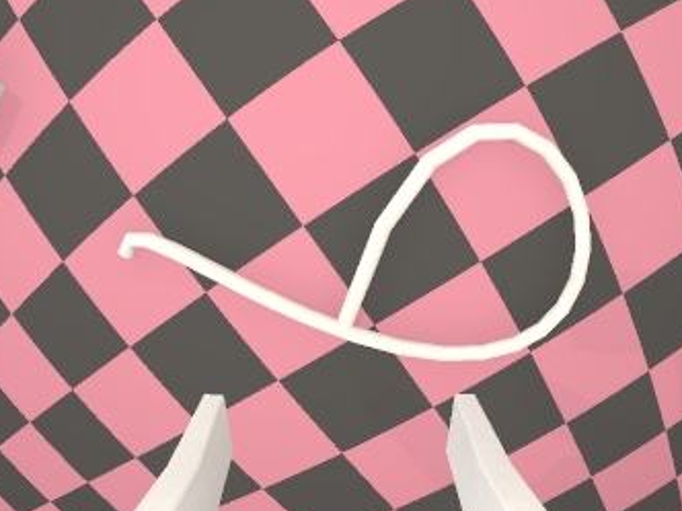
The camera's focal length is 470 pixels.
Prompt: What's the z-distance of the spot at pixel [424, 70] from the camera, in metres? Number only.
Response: 0.163

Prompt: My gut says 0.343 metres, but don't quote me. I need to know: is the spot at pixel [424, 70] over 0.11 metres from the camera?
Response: Yes

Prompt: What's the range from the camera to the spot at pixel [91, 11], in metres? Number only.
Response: 0.158

